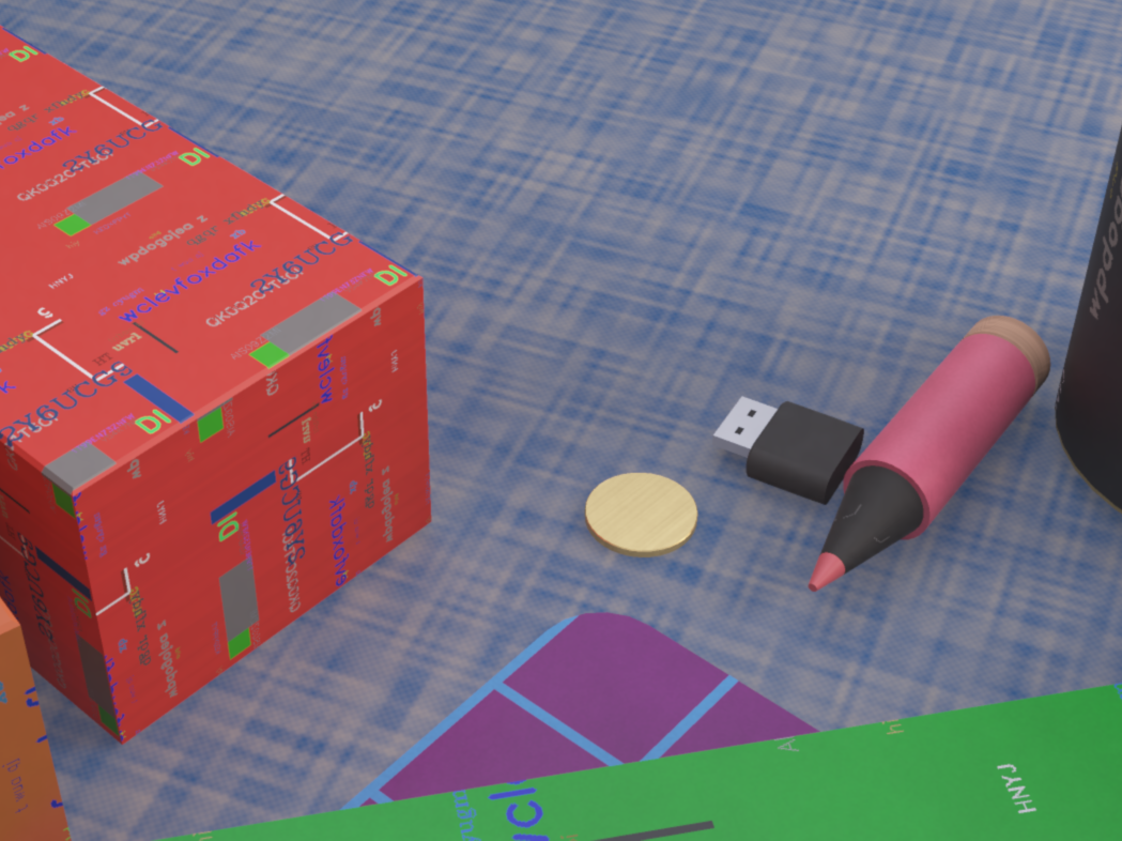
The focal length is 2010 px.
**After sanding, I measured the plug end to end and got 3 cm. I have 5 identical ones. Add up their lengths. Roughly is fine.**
15 cm

